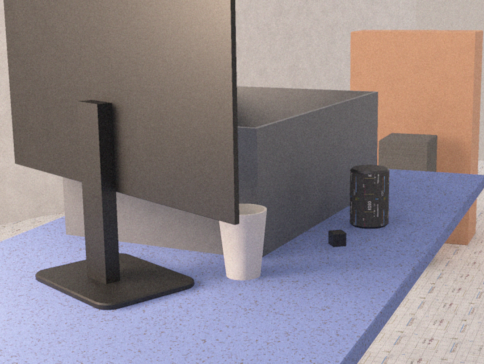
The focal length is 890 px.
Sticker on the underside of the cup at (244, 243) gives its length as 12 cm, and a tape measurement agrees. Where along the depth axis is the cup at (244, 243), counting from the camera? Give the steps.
Actual size ≈ 12.0 cm (from the question)
Endpoints: (236, 279), (244, 204)
Size in pixels = √((244 − 236)² + (279 − 204)²) = 75 px
Depth = focal length × actual size ÷ size in pixels = 890 × 12.0 ÷ 75 = 142.4 cm
